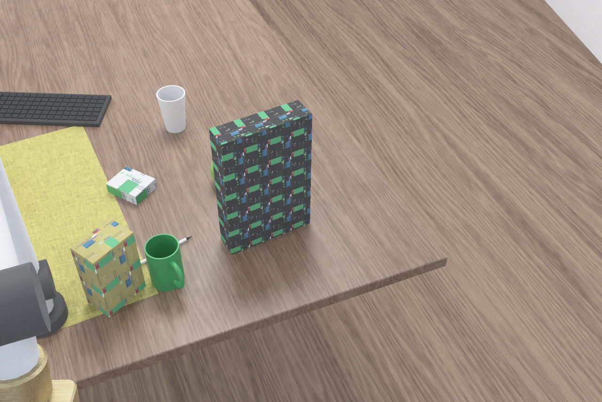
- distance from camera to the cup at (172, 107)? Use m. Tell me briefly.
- Measured from the camera, the cup at (172, 107) is 1.71 m away.
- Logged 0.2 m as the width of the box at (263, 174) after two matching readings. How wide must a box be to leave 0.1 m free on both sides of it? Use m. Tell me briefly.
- Going by the figure you gave, it's 0.4 m.
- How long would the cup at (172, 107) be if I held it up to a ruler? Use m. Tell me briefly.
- The true length of the cup at (172, 107), not its pixel size, is 0.12 m.
